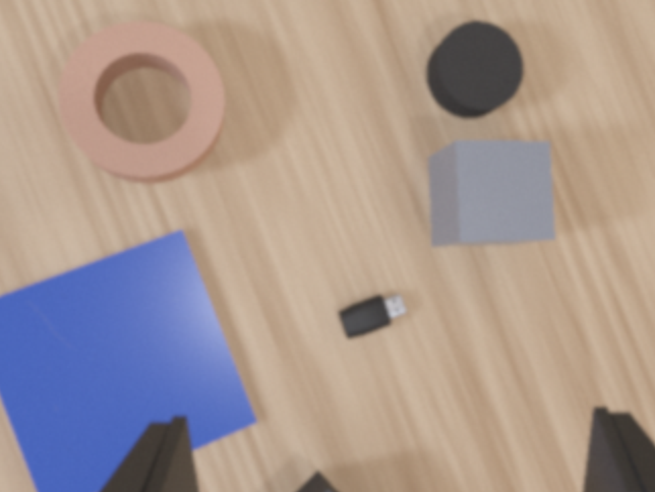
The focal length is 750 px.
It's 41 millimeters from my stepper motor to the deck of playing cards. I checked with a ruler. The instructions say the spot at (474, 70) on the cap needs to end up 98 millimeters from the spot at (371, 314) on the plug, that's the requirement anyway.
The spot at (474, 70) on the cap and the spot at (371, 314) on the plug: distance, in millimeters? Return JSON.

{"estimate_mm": 101}

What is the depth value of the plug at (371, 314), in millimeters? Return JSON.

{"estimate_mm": 281}

